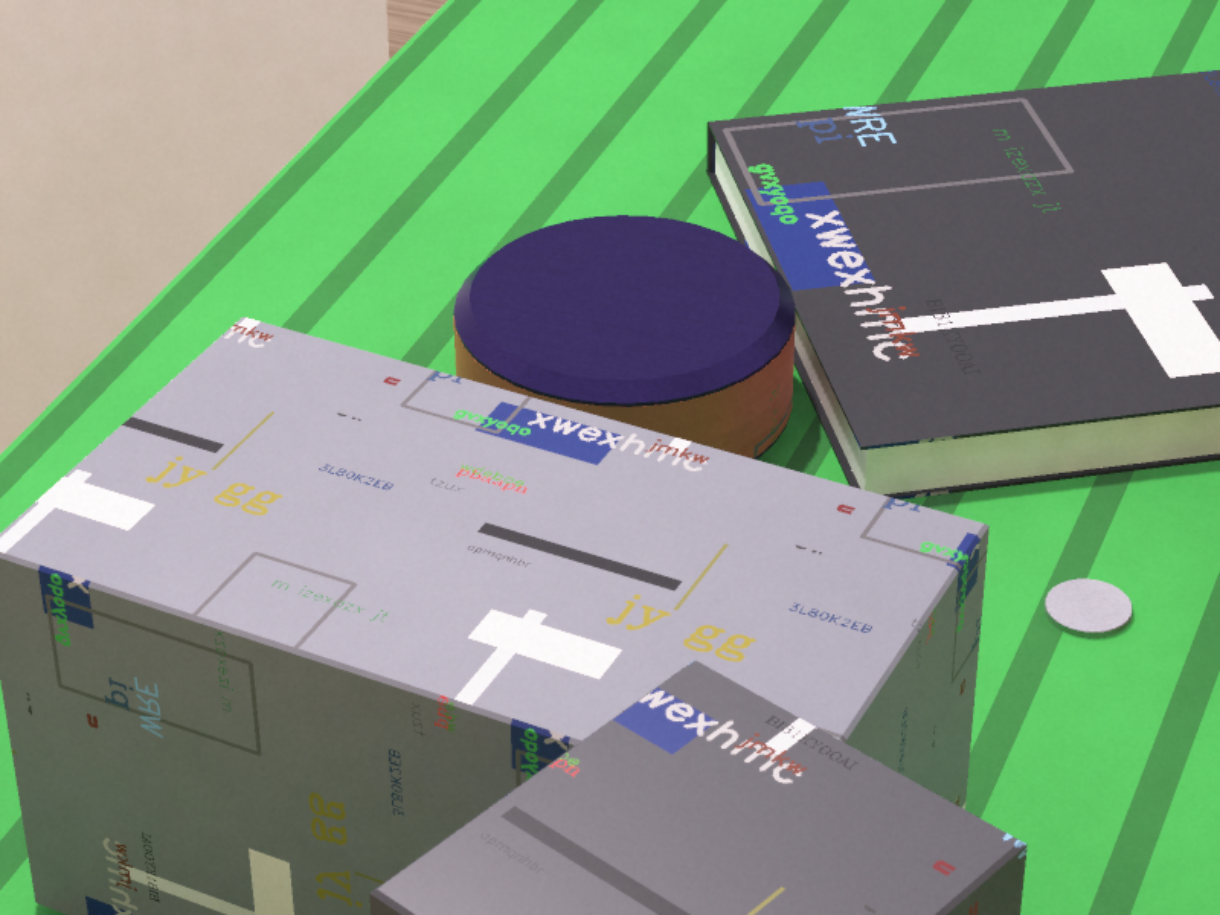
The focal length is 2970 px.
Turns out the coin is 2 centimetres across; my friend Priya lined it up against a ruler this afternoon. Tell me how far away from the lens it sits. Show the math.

Real span ≈ 2.0 cm (from the question)
Edges: (1045, 608), (1132, 608)
Span in pixels = 1132 - 1045 = 87 px
Distance from the camera = focal length × real span / span in pixels = 2970 × 2.0 / 87 = 68.3 cm
